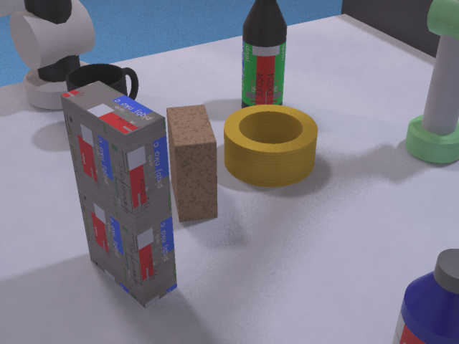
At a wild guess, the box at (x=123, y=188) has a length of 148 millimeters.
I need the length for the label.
around 197 millimeters
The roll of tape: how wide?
I'd put it at 107 millimeters.
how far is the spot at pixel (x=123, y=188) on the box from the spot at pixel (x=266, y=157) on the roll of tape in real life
About 233 millimeters, straight-line.
